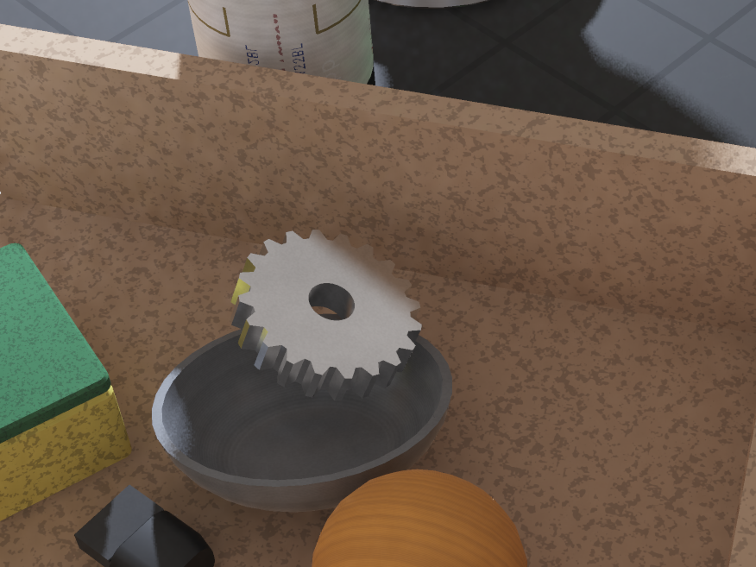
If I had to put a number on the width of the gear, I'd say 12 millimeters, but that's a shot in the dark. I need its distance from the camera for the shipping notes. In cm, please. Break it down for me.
Physical size ≈ 5.7 cm
Endpoints: (238, 278), (412, 352)
Size in the image = √((412 - 238)² + (352 - 278)²) = 189 px
Focal length ≈ 1620 px
Depth = focal length · physical size / size in the image = 1620 · 5.7 / 189 = 48.9 cm
